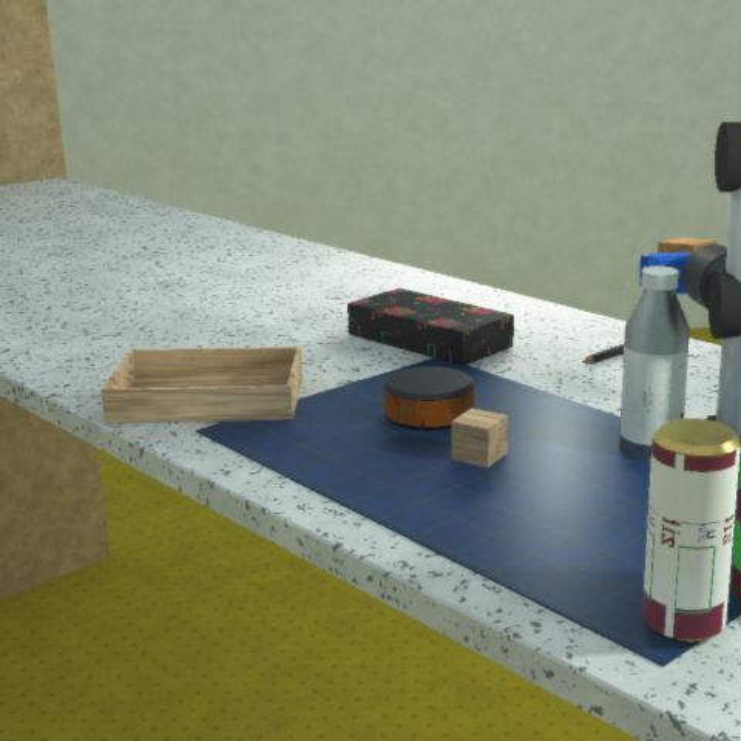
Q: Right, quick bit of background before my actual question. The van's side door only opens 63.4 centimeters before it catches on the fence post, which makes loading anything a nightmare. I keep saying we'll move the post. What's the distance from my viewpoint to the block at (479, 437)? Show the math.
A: Real size: about 4.7 cm
Edge pixels: (453, 437), (507, 437)
Size in pixels = 507 - 453 = 54 px
Focal length: about 1160 px
Depth = focal length * real size / size in pixels = 1160 * 4.7 / 54 = 101.0 cm
